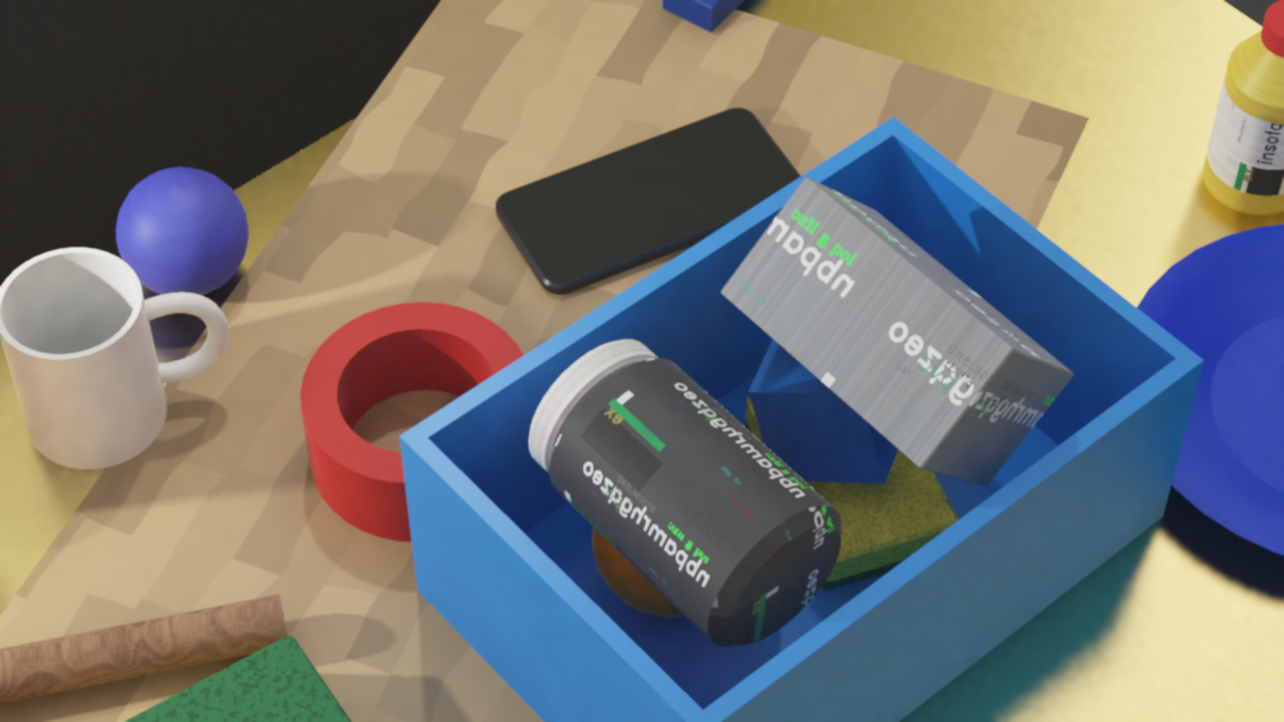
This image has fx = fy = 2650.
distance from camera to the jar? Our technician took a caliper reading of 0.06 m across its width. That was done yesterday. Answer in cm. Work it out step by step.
Physical size: about 6.0 cm, as given
Edge pixels: (622, 553), (744, 427)
Size in pixels = sqrt((744 - 622)^2 + (553 - 427)^2) = 175 px
Distance = focal length * physical size / size in pixels = 2650 * 6.0 / 175 = 90.9 cm
